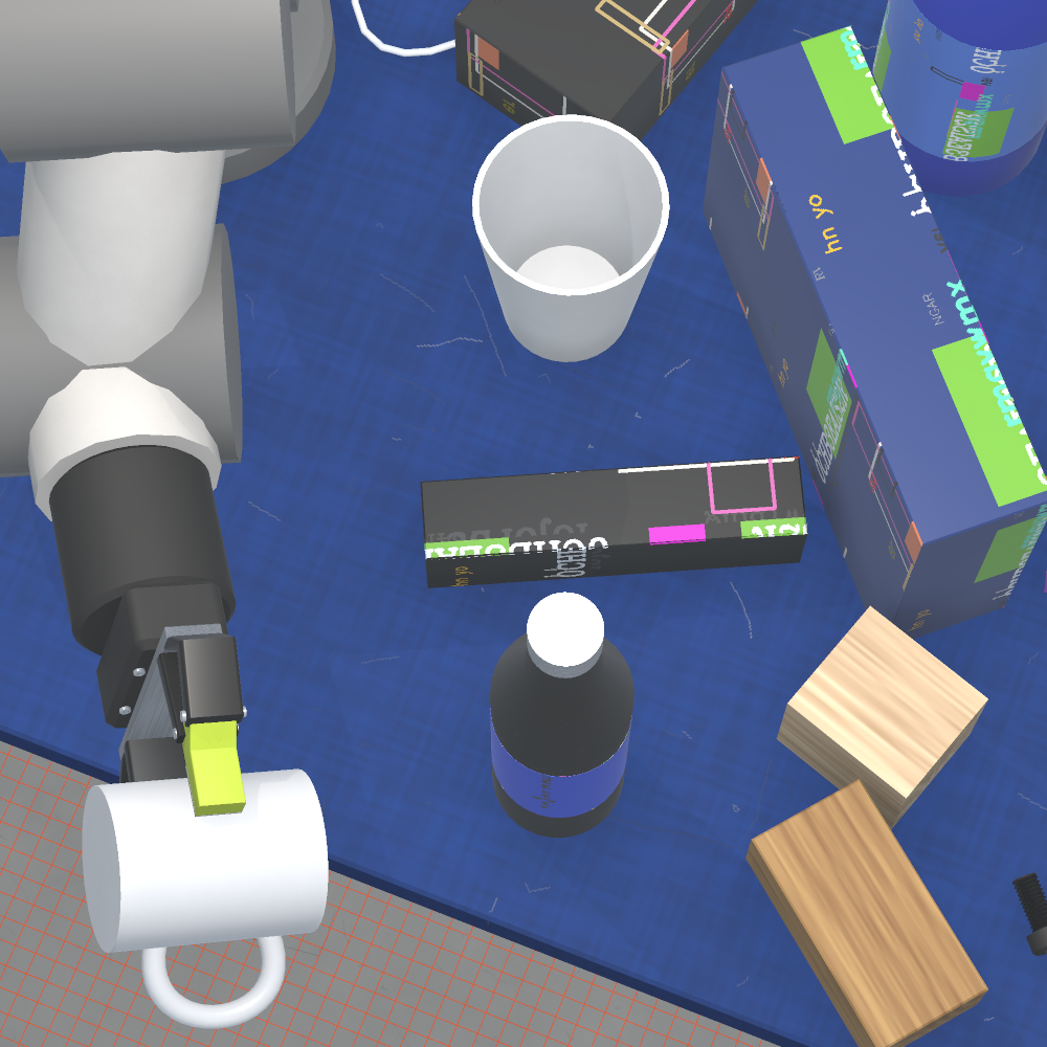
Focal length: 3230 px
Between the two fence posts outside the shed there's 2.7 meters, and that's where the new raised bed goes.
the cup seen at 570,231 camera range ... 1.5 meters.
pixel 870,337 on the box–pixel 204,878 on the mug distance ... 0.4 meters.
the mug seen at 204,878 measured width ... 0.1 meters.
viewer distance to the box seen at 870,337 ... 1.4 meters.
